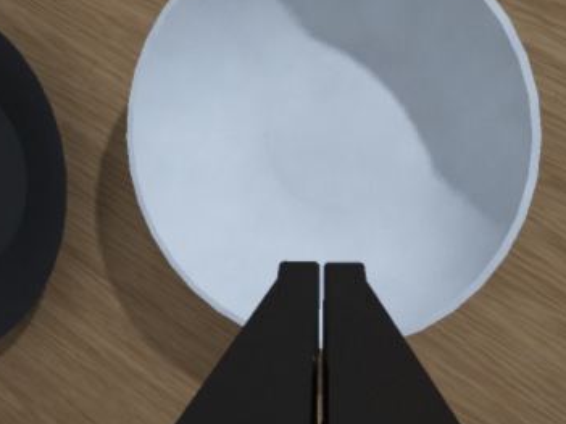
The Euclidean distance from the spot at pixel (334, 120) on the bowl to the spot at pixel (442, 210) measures 6.3cm.
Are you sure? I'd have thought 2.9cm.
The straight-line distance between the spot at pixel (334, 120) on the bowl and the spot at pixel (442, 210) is 6.3cm.
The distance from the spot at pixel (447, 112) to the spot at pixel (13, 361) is 28.2cm.
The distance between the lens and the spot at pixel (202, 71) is 27.8cm.
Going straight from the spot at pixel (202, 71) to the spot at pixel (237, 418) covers 22.1cm.
